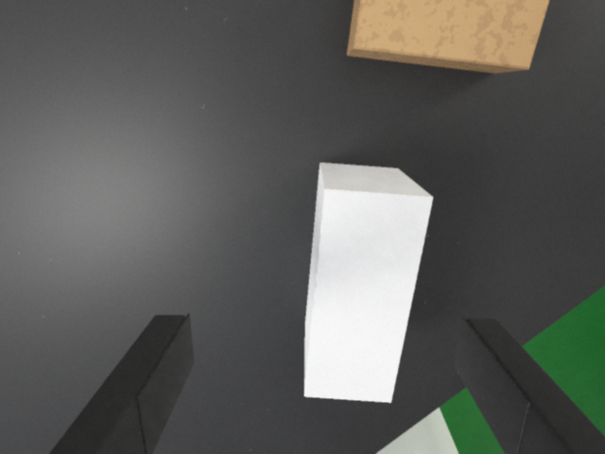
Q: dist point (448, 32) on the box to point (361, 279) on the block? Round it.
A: 10 cm or so.
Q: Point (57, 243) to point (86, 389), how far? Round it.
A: I get 11 cm.
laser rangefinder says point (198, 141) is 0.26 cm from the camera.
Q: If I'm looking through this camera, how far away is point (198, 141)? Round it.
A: Roughly 19 cm. The 0.26 cm figure must have the wrong number or unit.
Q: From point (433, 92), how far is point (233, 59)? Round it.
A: Somewhere around 10 cm.
